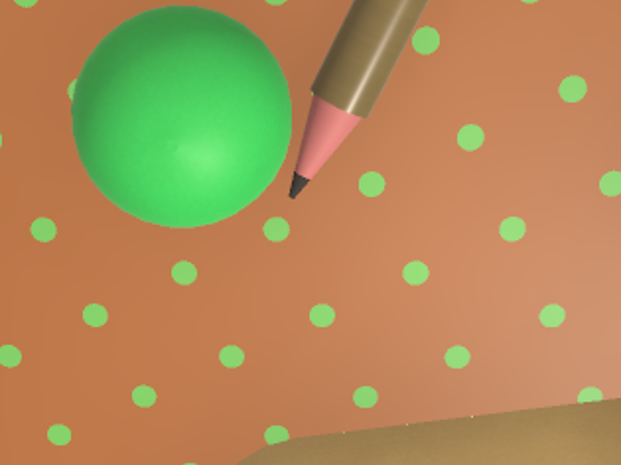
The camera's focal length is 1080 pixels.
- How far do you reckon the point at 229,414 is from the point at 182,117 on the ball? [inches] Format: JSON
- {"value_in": 3.4}
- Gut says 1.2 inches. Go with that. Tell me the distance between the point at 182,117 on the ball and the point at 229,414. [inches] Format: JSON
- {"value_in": 3.4}
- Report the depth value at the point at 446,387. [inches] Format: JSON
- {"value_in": 9.3}
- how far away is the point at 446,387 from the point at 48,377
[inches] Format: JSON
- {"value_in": 3.4}
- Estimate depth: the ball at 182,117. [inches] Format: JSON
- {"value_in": 6.9}
